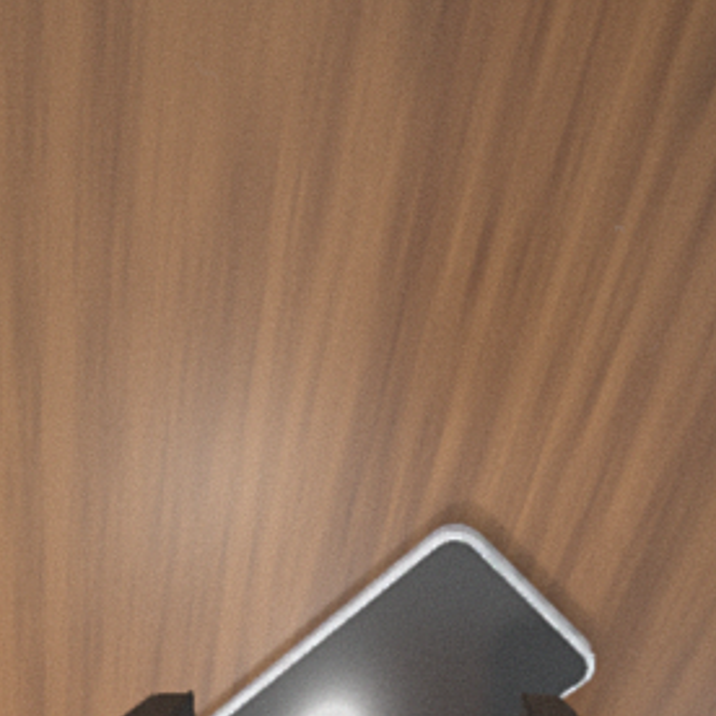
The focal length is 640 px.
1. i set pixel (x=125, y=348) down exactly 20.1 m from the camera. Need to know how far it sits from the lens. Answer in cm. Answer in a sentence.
That 20.1 m doesn't fit this picture. I'd estimate 20.1 cm.
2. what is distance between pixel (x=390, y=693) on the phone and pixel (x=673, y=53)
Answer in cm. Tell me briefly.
About 19.7 cm, straight-line.
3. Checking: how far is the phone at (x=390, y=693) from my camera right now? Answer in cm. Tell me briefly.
Depth: 19.6 cm.
